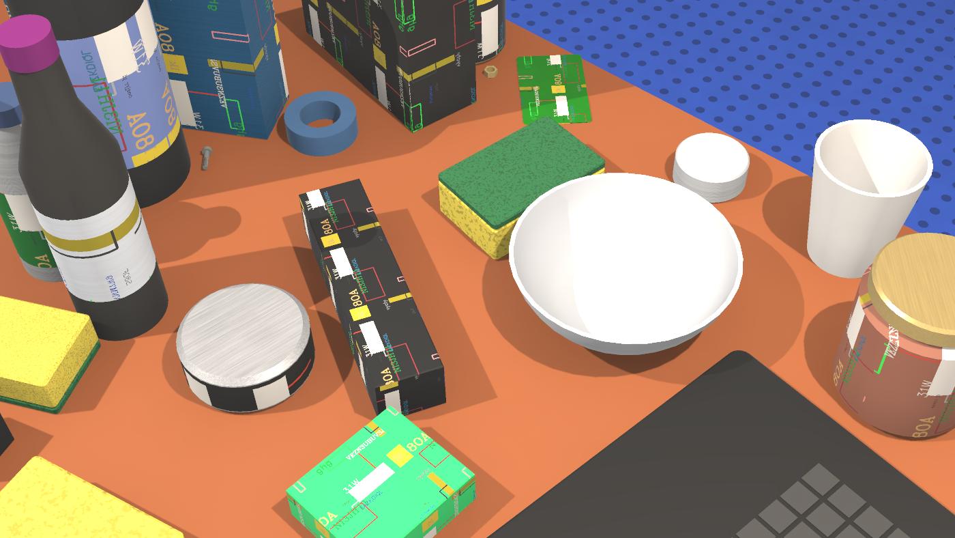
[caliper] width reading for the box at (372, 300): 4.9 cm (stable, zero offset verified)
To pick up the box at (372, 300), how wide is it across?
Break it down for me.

Actual size ≈ 4.9 cm (as stated)
No estimate is needed, so the answer is 4.9 cm.
